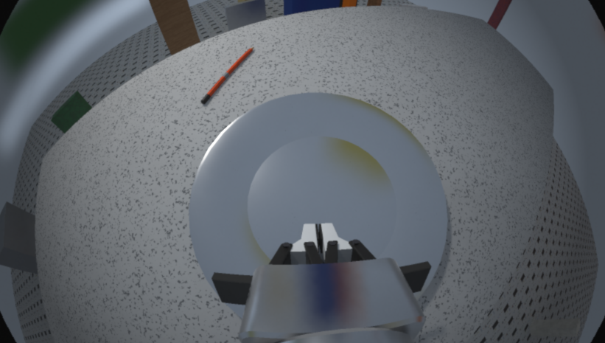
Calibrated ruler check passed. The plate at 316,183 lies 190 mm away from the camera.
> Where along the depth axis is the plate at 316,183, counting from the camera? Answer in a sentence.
Relative to the camera, the plate at 316,183 sits at a depth of 190 mm.
